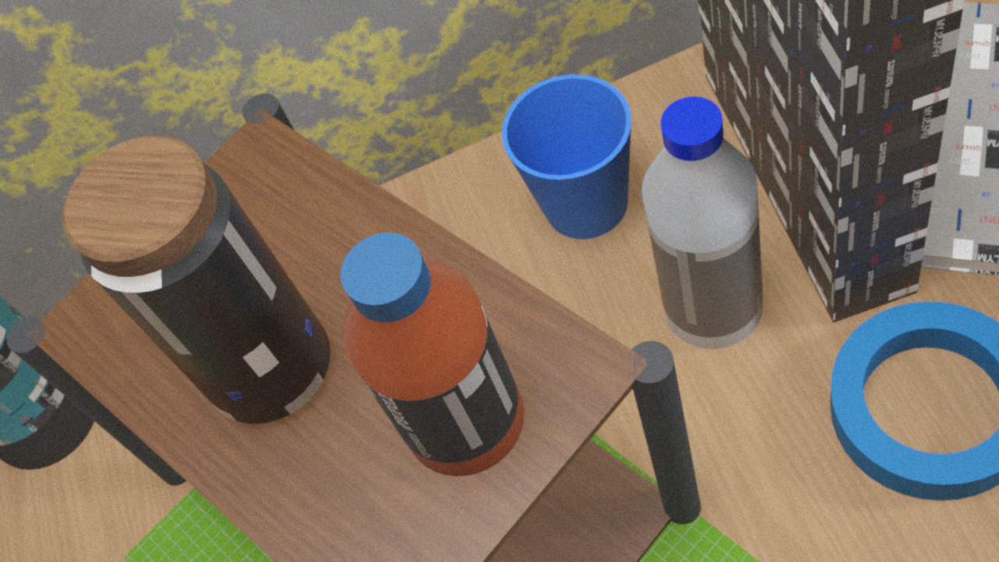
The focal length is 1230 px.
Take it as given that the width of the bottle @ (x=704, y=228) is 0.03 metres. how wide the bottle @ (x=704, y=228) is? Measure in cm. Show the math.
Actual size = 3.0 cm, as given
Answer: 3.0 cm
